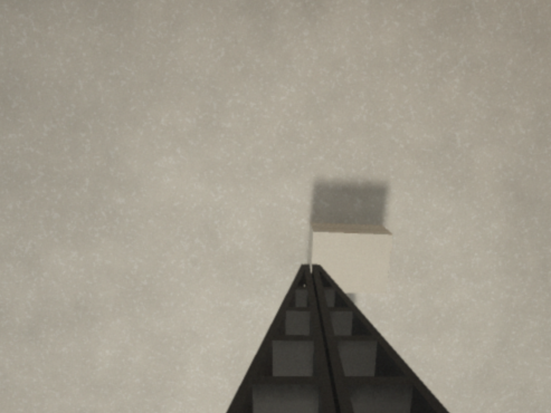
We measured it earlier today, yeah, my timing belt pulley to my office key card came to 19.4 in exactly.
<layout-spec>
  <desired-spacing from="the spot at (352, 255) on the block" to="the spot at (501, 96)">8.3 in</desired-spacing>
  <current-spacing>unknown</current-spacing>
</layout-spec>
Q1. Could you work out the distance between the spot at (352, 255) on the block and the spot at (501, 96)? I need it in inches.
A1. about 6.7 in

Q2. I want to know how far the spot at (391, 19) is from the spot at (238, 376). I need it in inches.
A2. about 12.5 in

